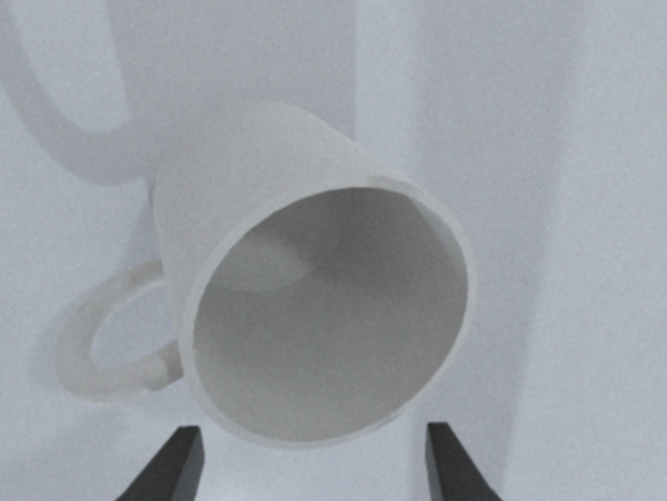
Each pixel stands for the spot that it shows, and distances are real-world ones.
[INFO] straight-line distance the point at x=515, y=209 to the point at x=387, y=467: 16.2 centimetres.
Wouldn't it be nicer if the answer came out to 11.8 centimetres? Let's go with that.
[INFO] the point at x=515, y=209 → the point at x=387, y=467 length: 16.2 centimetres.
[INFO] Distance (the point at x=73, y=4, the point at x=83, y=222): 7.3 centimetres.
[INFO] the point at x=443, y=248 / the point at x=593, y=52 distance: 15.4 centimetres.
